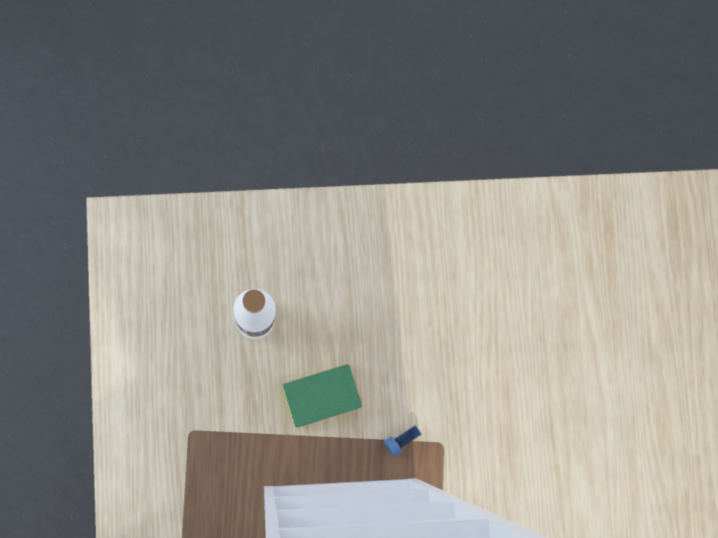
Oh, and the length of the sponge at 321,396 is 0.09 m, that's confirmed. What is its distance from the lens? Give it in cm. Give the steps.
Actual size ≈ 9.0 cm (from the question)
Edges: (288, 406), (355, 385)
Apparent size = √((355 - 288)² + (406 - 385)²) = 70 px
Focal length ≈ 760 px
Depth = focal length · actual size / apparent size = 760 · 9.0 / 70 = 97.7 cm
